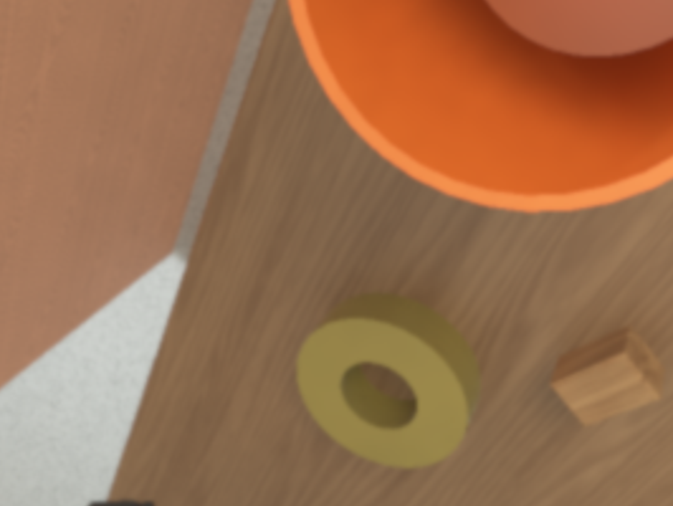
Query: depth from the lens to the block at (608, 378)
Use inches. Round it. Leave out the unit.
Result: 10
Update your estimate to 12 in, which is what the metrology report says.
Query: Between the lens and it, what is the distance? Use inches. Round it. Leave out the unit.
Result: 12
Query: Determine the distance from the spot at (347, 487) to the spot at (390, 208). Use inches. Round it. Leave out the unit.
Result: 7
